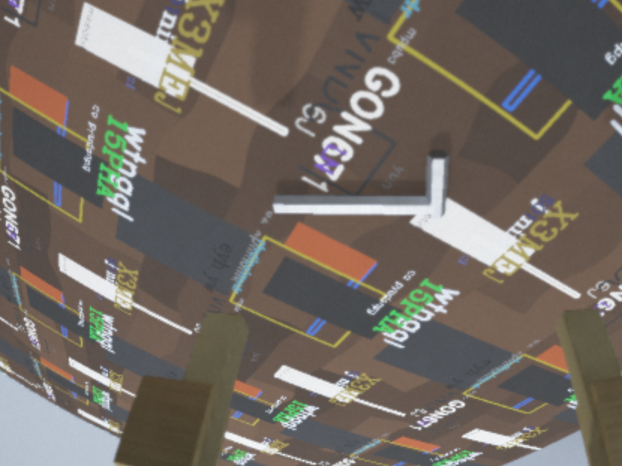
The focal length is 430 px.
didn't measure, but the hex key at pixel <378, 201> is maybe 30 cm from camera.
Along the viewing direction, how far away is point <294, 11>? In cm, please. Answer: 11.9 centimetres.
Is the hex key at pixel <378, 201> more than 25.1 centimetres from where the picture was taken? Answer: No.
